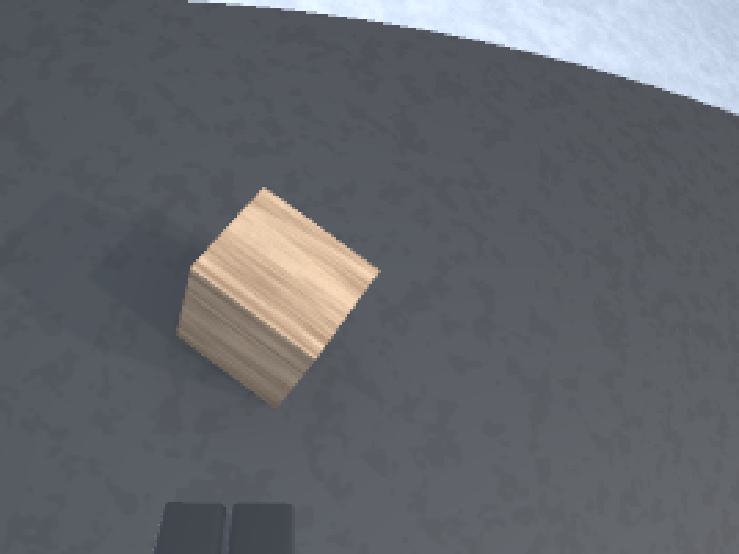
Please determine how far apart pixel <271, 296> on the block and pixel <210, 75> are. 5.6 inches
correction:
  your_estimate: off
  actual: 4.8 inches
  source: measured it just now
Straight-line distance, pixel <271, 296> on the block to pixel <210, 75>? 4.8 inches
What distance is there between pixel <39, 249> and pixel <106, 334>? 1.4 inches
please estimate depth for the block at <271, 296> 6.2 inches
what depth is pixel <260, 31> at 10.2 inches
